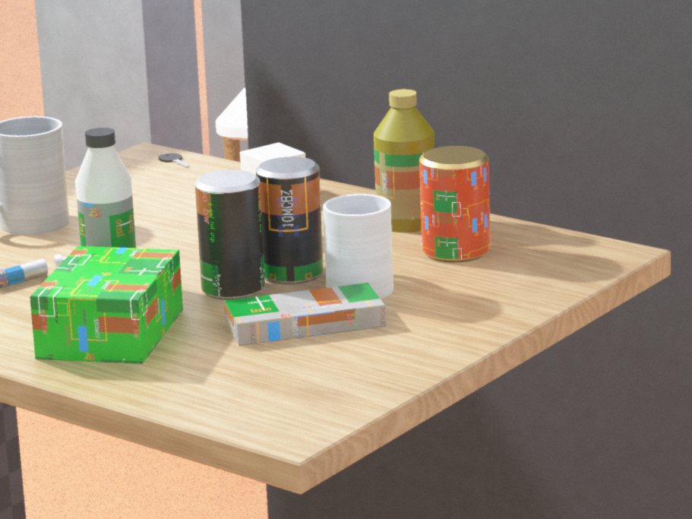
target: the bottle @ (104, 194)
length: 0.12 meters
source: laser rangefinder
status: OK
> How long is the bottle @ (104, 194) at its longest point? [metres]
0.12 meters
